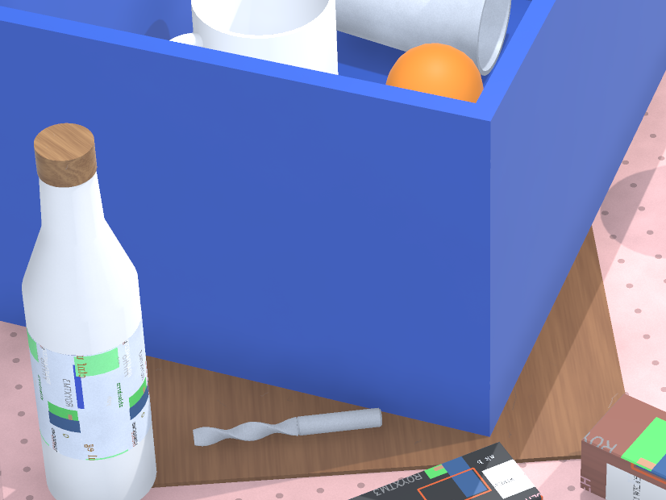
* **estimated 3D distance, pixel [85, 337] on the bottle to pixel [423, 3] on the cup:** 0.42 meters
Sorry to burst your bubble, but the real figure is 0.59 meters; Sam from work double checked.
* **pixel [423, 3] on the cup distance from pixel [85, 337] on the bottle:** 0.59 meters
